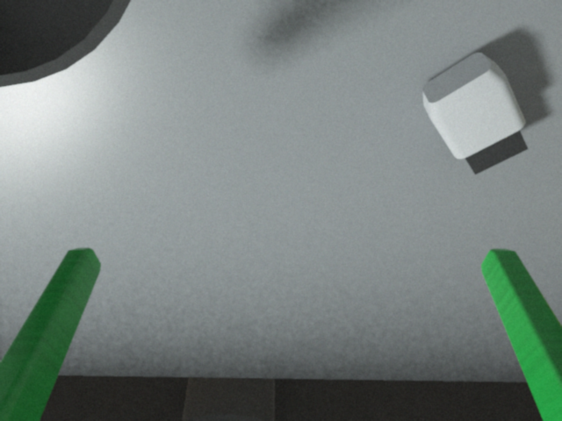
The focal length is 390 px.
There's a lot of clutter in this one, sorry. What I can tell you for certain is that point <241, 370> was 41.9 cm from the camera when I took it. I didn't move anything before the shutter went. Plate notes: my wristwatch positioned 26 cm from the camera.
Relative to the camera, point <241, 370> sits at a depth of 41.9 cm.
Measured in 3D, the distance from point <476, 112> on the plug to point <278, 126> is 9 cm.
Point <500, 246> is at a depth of 26.4 cm.
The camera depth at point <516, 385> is 55.7 cm.
